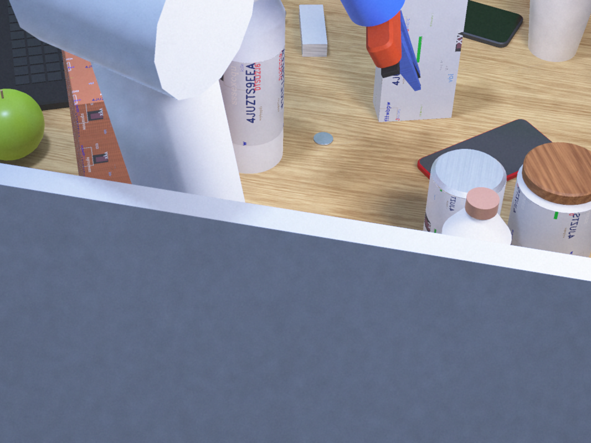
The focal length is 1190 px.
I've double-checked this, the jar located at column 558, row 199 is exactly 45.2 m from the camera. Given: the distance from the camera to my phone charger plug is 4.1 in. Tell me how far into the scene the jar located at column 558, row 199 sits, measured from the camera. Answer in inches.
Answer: That 45.2 m doesn't fit this picture. I'd estimate 45.2 in.
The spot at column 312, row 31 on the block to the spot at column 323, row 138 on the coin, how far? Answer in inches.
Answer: 7.6 in
